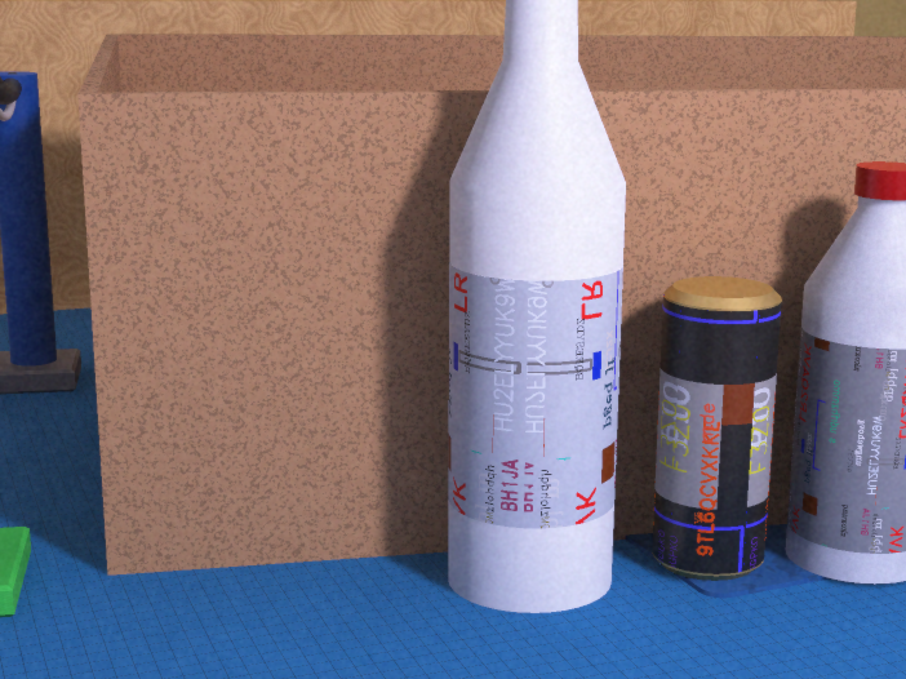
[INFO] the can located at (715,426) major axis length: 139 millimetres
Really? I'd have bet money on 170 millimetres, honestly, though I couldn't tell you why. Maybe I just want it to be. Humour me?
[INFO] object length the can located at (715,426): 139 millimetres
